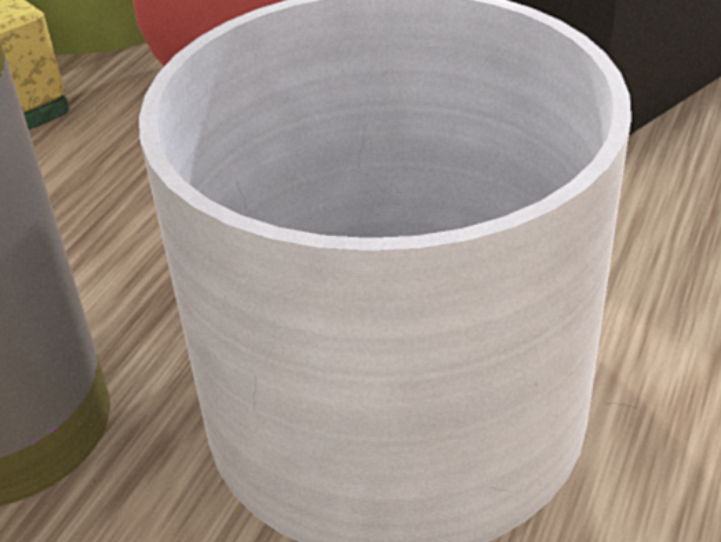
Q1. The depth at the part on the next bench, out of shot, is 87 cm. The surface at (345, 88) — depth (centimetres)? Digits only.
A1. 24

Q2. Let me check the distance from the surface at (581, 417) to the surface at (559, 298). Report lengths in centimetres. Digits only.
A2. 4.8

